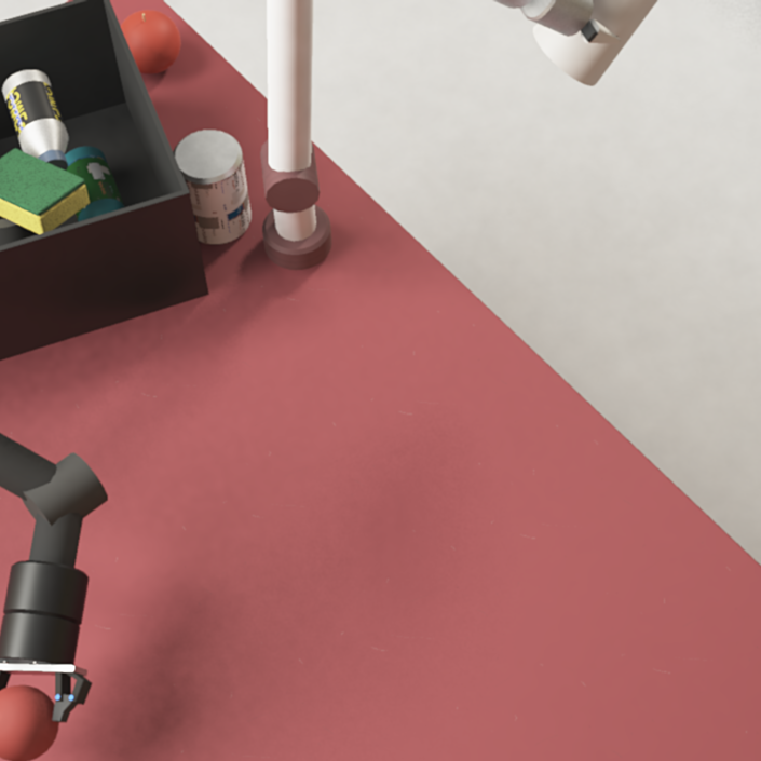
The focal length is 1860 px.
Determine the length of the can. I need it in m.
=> 0.12 m, roughly.
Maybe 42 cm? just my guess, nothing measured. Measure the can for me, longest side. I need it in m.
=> 0.12 m, roughly.
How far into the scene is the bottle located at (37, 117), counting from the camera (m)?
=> It's about 1.94 m away.
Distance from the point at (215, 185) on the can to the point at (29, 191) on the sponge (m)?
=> Estimated: 0.19 m.
